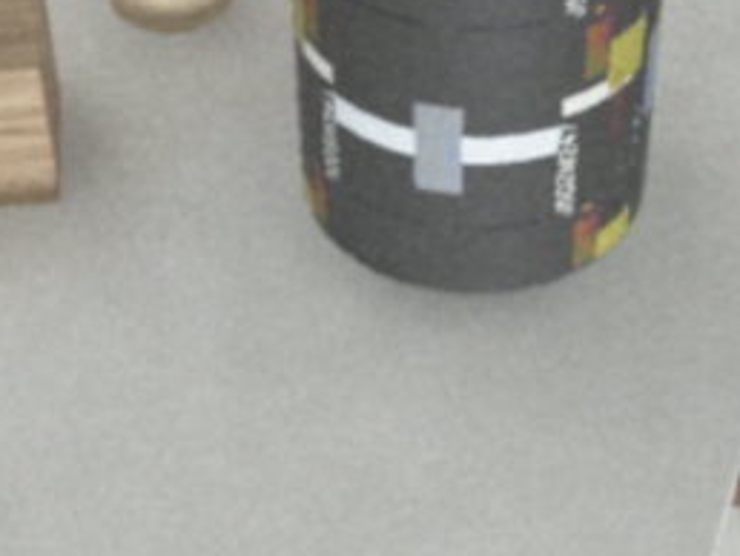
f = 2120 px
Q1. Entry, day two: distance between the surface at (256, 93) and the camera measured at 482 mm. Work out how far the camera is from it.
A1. 482 mm

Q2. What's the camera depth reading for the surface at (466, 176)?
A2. 408 mm

